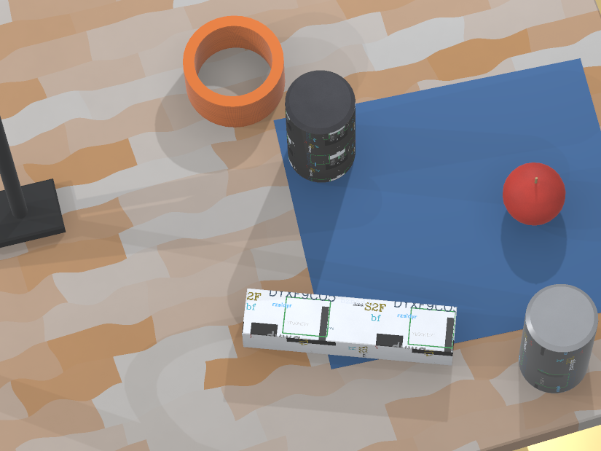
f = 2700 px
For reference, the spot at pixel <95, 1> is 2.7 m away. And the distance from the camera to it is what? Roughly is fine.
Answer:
2.7 m.
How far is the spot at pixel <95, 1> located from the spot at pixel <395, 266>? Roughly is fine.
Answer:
0.4 m.
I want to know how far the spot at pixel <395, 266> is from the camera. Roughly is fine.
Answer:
2.6 m.
